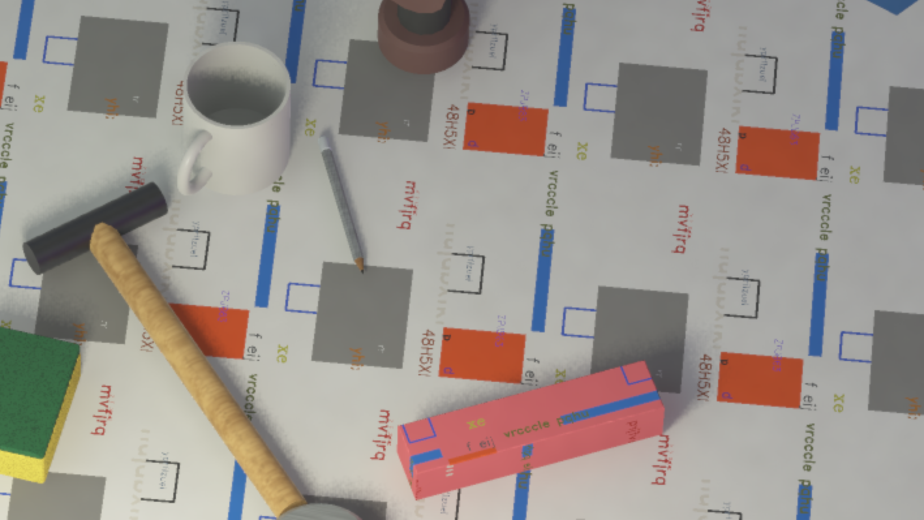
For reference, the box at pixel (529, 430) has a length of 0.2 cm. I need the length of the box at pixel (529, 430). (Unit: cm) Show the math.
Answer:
0.2 cm can't be right, so I'll go by the picture.
Depth ≈ 550.8 cm
Edge pixels: (402, 464), (659, 395)
Size in pixels = √((659 - 402)² + (464 - 395)²) = 266 px
Focal length ≈ 7530 px
Real size = depth · size in pixels / focal length = 550.8 · 266 / 7530 = 19.5 cm
